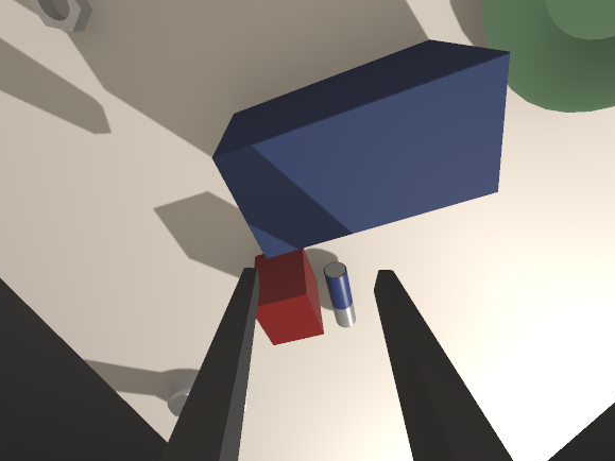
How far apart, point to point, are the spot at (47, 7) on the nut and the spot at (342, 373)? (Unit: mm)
381 millimetres

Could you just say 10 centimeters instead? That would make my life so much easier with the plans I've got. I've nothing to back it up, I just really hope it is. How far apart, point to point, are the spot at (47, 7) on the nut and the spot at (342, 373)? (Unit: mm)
381 millimetres

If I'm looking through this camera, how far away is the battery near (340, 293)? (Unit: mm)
236 millimetres

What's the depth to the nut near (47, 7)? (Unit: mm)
127 millimetres

